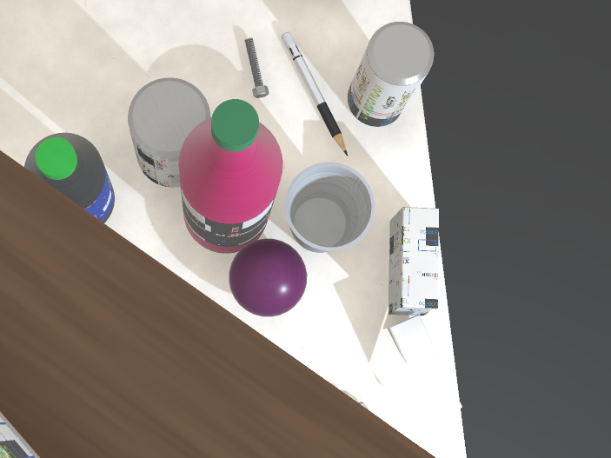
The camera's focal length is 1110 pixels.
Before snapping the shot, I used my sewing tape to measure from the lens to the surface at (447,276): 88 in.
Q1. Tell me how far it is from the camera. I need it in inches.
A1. No need to estimate: it's 88 in.

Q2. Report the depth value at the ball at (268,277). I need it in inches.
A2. That's 44.6 in.

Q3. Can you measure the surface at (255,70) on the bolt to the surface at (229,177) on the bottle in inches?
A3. I get 13 in.

